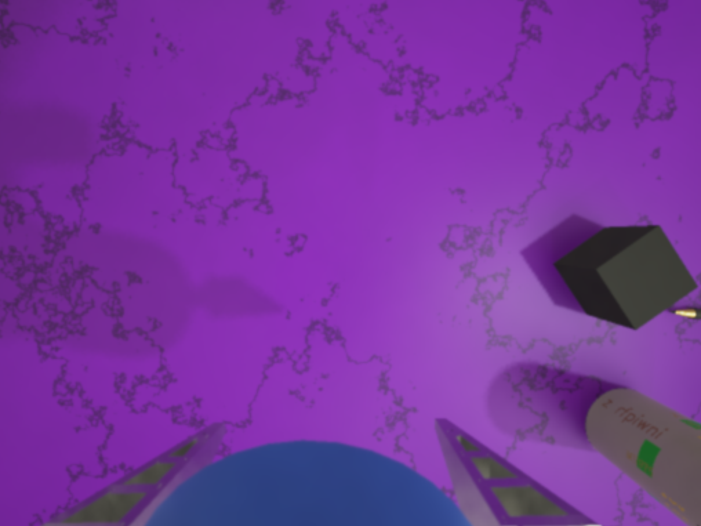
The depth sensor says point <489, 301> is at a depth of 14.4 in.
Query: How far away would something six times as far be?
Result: It works out to 86.4 in.
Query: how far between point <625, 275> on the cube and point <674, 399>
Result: It comes to 7.1 in.
